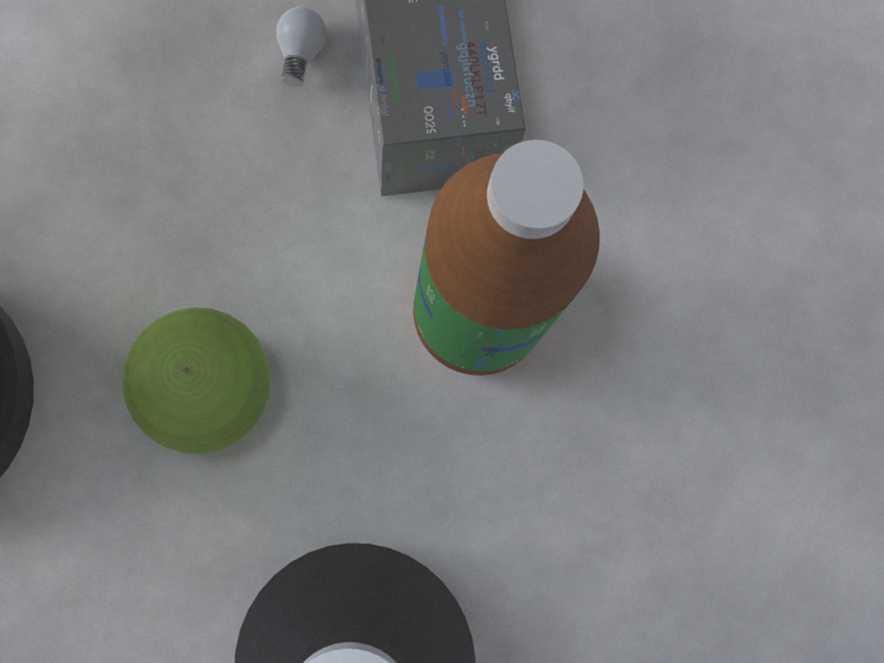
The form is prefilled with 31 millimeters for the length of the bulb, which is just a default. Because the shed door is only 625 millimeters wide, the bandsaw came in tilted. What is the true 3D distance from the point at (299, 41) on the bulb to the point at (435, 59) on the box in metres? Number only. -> 0.09
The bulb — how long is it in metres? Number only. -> 0.039
